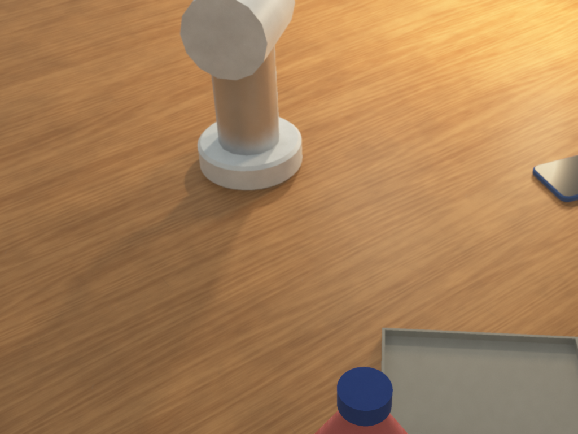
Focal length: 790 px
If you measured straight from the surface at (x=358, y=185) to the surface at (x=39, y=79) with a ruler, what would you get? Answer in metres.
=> About 0.539 m, straight-line.
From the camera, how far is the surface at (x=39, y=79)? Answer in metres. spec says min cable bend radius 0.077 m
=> 1.185 m or so.
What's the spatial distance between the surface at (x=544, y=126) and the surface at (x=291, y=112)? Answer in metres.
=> It comes to 0.333 m.
